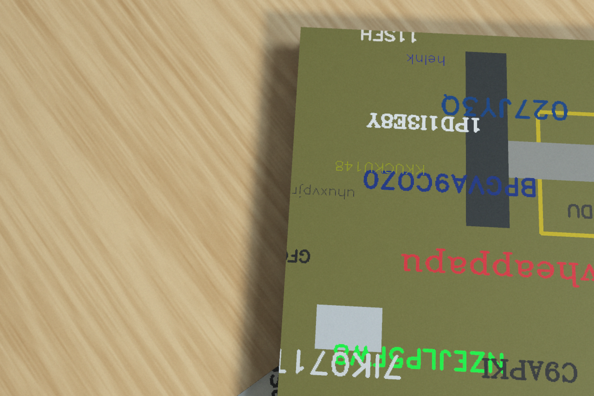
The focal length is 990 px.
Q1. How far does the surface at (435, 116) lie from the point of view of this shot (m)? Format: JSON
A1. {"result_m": 0.359}

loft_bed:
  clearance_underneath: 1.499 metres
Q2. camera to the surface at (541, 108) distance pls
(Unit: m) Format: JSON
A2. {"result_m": 0.36}

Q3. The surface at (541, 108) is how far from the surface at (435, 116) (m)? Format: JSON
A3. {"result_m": 0.039}

